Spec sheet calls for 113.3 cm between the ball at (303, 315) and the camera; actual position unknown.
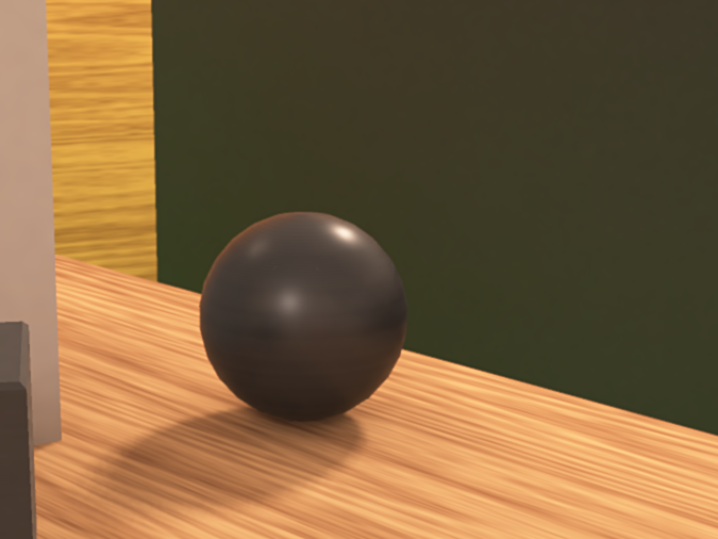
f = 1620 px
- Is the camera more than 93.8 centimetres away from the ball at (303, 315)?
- No
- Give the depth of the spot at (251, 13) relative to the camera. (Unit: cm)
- The distance between the lens and the spot at (251, 13) is 102.3 centimetres.
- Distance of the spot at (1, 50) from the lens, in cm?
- The distance between the lens and the spot at (1, 50) is 34.6 centimetres.
